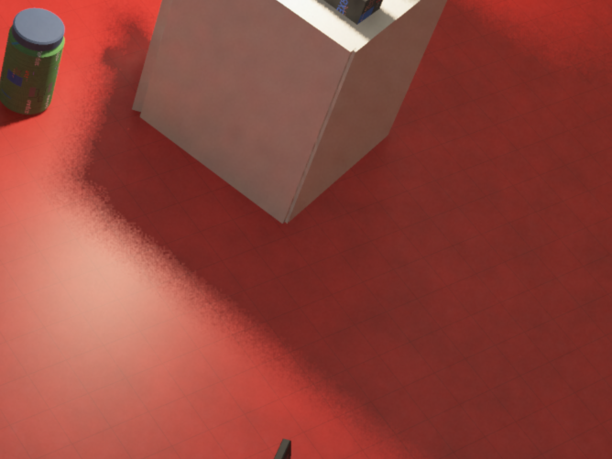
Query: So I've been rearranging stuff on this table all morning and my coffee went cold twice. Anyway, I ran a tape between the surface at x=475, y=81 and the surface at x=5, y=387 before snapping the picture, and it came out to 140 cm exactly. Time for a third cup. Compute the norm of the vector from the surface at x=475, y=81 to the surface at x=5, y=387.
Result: 140 cm.
